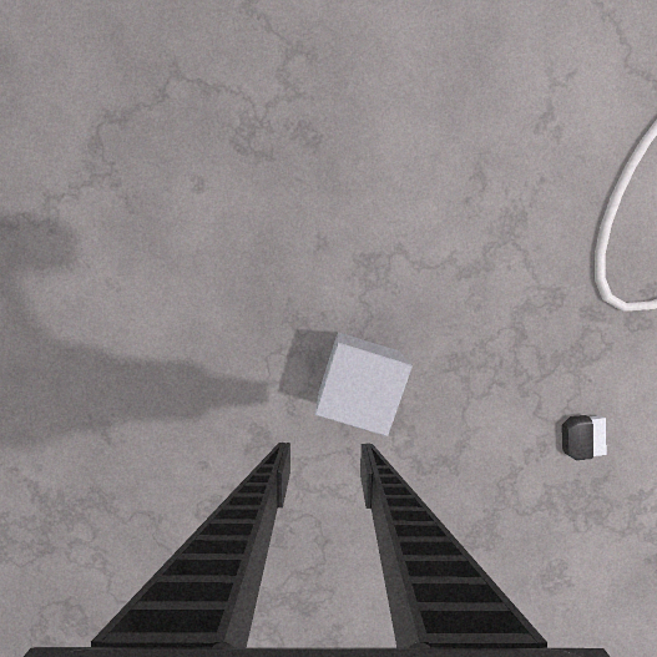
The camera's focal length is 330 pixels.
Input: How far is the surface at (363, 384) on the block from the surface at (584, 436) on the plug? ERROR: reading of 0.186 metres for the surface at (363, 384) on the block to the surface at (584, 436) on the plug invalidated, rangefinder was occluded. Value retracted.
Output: roughly 0.177 metres
